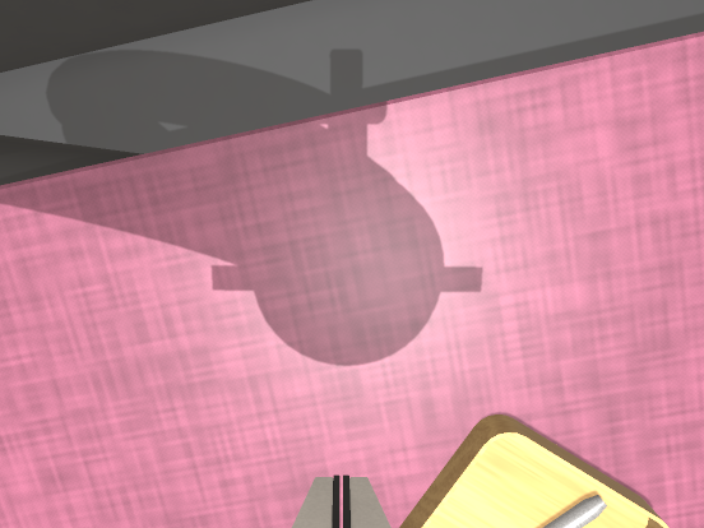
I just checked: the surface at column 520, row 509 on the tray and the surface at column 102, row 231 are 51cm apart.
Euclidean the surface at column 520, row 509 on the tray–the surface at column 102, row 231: 51cm.
